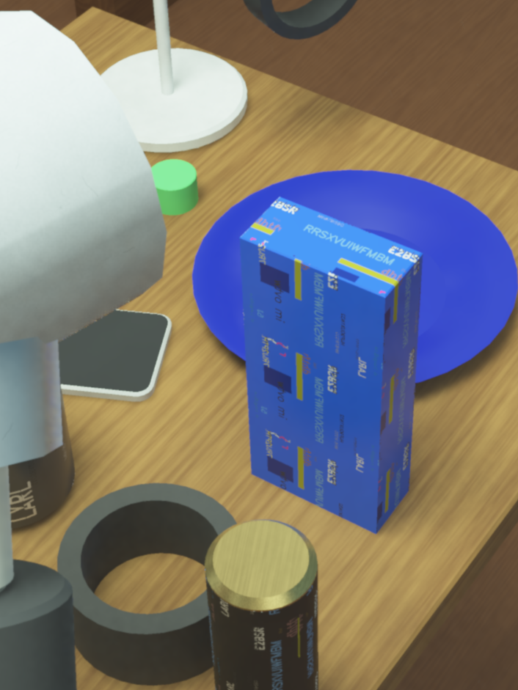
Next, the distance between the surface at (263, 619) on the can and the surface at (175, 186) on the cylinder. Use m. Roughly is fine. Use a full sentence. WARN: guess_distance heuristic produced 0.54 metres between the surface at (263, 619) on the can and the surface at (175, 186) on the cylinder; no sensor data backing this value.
The straight-line distance between the surface at (263, 619) on the can and the surface at (175, 186) on the cylinder is 0.45 metres.
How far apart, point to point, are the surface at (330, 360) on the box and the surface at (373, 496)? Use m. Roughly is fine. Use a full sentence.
Taking depth into account, the surface at (330, 360) on the box and the surface at (373, 496) are 0.1 metres apart.
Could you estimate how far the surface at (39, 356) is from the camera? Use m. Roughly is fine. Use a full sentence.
The surface at (39, 356) sits 0.49 metres from the camera.
